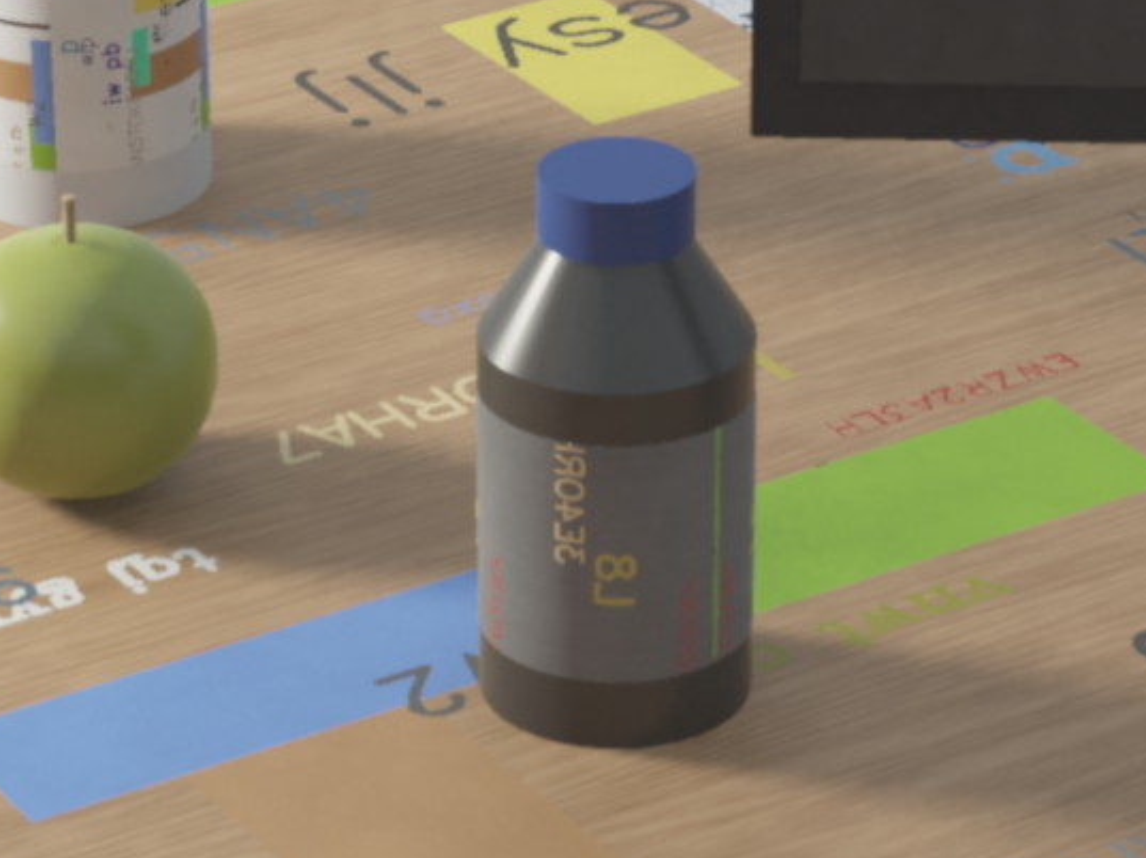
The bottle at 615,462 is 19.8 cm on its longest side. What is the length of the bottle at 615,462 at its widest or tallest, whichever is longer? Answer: 19.8 cm.
